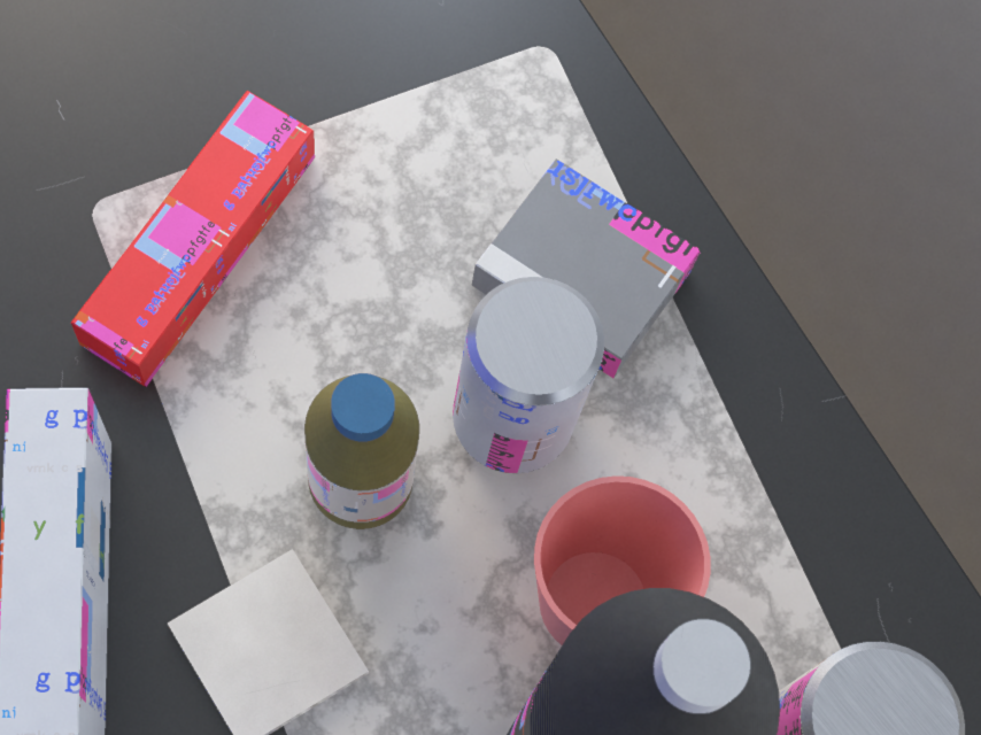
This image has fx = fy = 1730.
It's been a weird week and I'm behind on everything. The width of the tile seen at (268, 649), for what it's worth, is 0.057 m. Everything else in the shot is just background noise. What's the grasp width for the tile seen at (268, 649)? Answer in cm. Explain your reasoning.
Actual size = 5.7 cm (given)
So the width is 5.7 cm.
